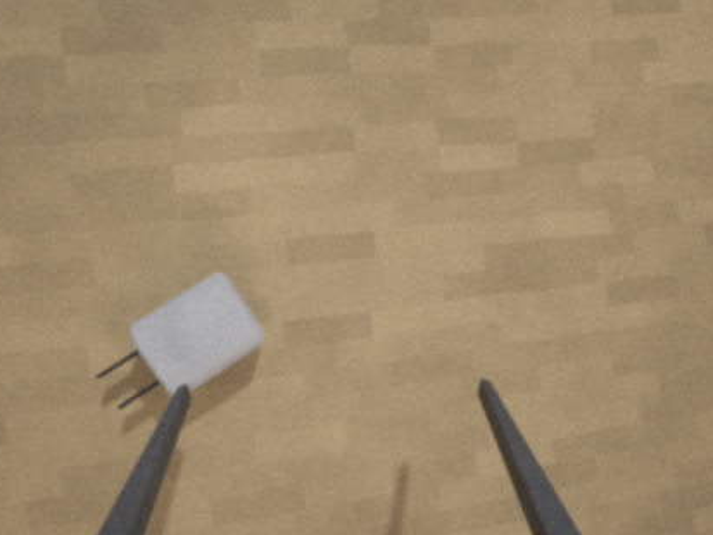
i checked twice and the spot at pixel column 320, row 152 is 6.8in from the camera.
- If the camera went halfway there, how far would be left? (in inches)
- 3.4in
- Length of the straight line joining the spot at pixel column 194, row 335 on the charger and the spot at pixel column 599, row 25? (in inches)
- About 8.5in
